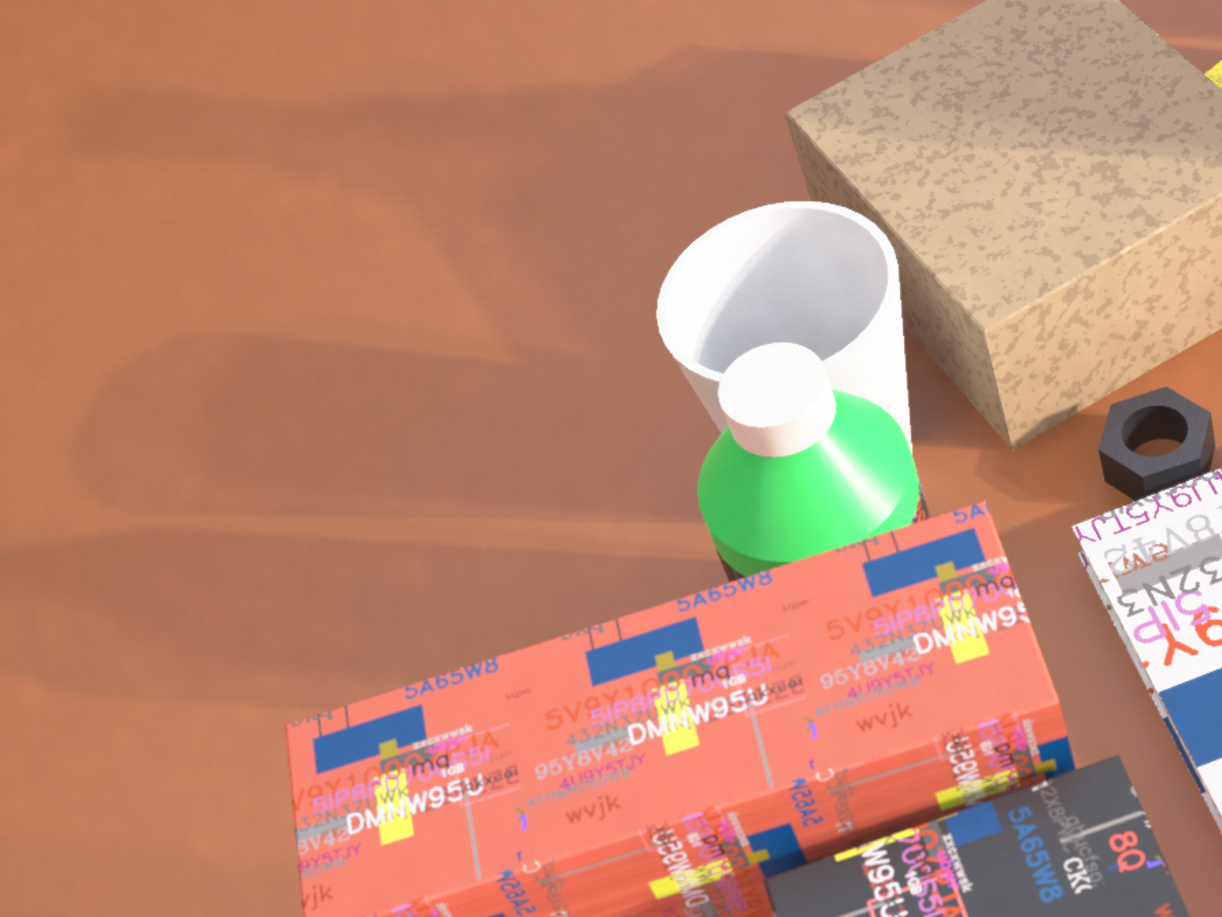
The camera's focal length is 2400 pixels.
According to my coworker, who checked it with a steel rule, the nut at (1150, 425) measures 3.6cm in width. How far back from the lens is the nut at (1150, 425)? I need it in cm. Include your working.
Actual size ≈ 3.6 cm, as given
Edges: (1100, 460), (1211, 424)
Apparent size = sqrt((1211 - 1100)^2 + (460 - 424)^2) = 117 px
Depth = focal length * actual size / apparent size = 2400 * 3.6 / 117 = 73.8 cm
